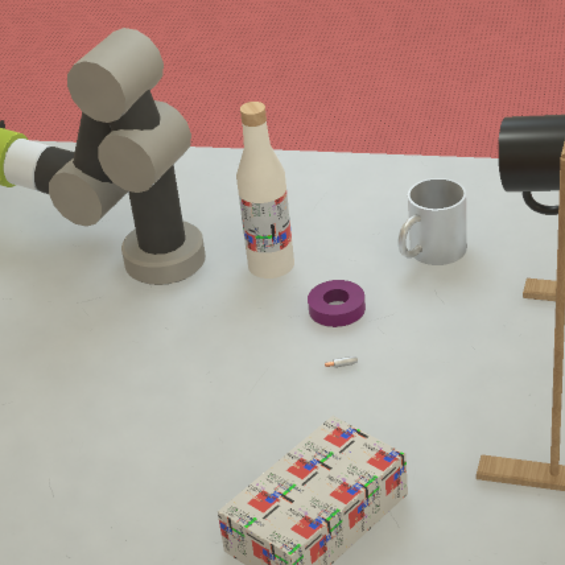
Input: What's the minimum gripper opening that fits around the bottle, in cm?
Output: 6 centimeters.
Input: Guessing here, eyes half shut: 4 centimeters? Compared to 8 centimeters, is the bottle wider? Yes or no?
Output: No.
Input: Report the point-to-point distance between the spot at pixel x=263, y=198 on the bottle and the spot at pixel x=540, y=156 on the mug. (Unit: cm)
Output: 43 centimeters.
